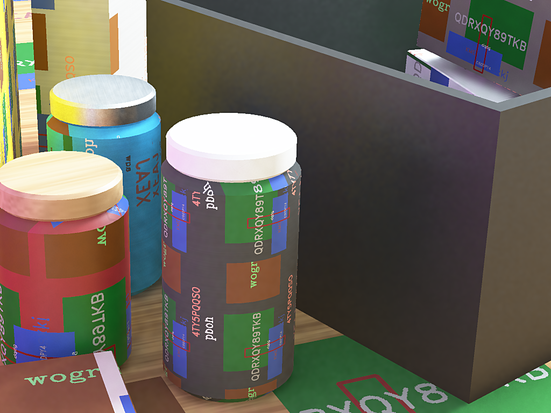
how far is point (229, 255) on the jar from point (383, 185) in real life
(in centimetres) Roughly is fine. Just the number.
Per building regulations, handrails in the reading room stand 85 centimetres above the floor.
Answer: 11
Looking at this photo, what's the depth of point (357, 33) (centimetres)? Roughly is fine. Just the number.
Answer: 93
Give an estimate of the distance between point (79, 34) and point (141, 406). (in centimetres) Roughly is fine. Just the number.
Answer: 31
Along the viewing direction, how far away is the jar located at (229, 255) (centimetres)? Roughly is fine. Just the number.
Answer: 61
